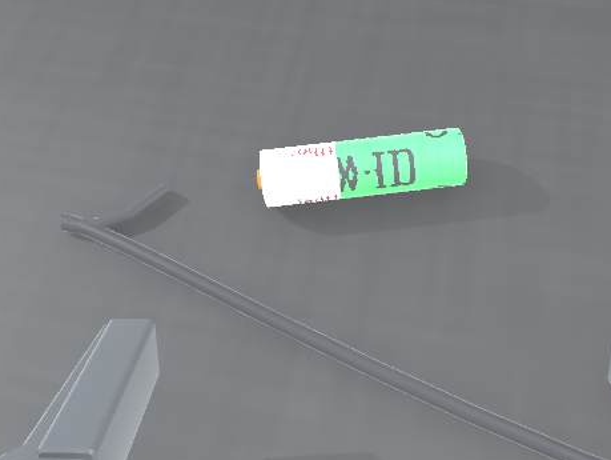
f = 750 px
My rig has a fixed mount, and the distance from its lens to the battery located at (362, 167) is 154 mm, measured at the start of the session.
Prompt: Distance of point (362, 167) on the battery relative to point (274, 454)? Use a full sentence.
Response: Going straight from point (362, 167) on the battery to point (274, 454) covers 59 mm.

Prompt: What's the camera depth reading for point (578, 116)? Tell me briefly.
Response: Point (578, 116) has a depth from the camera of 169 mm.

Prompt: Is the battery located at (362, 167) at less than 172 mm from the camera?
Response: yes

